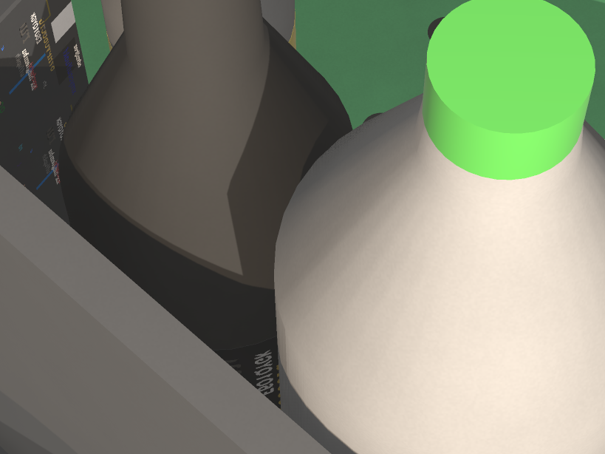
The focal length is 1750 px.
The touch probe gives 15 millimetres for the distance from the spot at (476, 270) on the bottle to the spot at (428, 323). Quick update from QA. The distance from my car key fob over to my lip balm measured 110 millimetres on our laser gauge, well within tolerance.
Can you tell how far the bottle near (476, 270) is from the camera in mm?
299 millimetres
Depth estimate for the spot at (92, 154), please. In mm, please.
381 millimetres
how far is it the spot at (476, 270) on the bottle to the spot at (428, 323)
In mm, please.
15 millimetres
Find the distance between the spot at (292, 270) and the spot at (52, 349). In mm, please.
85 millimetres
